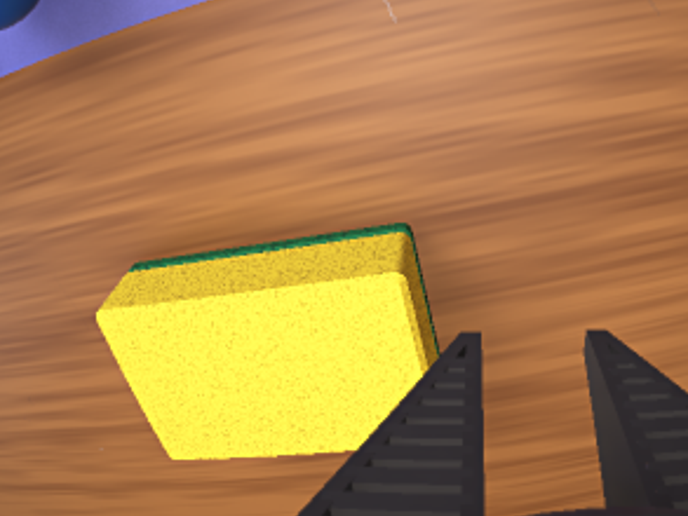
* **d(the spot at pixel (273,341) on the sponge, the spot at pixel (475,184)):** 8 cm
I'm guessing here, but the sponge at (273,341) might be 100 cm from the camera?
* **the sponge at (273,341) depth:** 20.1 cm
